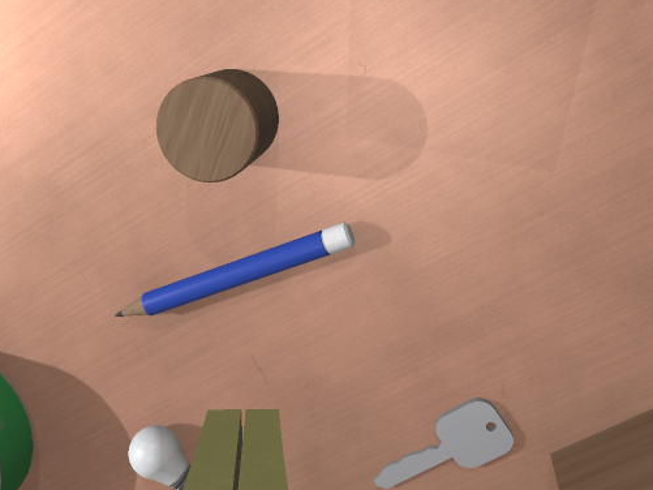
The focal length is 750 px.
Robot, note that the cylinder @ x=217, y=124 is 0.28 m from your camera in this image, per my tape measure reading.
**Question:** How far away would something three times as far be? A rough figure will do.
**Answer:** That would be 0.84 m.

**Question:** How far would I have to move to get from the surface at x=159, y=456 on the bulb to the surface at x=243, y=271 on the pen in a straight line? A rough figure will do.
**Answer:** Straight line: 0.1 m.

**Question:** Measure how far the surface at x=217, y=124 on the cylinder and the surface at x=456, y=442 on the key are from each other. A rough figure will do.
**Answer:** 0.18 m

